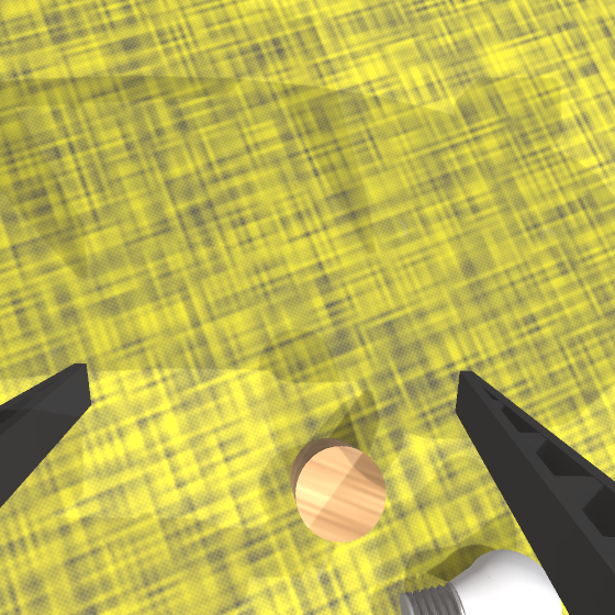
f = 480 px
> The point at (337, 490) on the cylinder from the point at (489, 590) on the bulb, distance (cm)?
5.9 cm
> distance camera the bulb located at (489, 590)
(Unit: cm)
15.3 cm
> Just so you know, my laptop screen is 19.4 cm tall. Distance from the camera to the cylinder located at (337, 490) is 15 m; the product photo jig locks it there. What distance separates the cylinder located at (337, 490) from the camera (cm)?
I think there's been a mix-up: it looks like 14.8 cm, not 15 m.
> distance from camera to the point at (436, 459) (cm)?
18.2 cm
